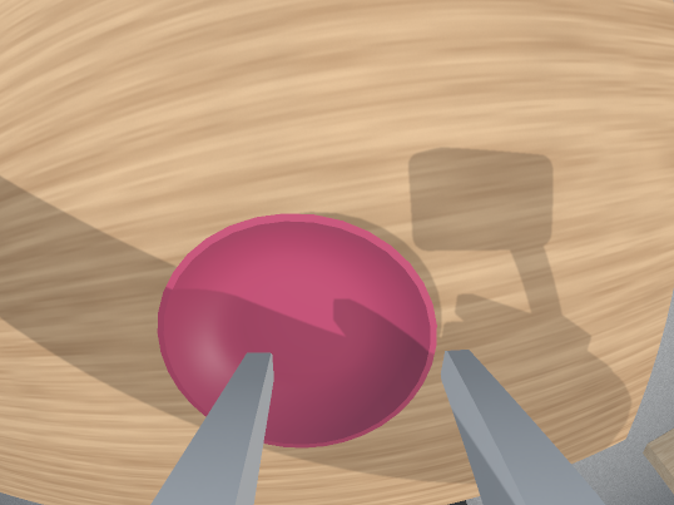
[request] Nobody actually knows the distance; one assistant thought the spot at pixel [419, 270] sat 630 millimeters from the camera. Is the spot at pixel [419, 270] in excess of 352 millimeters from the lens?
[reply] no
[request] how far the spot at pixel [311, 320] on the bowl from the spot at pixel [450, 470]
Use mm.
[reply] 160 millimeters
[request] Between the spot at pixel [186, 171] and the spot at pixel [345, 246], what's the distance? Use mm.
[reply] 75 millimeters
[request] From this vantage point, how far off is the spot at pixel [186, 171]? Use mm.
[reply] 153 millimeters
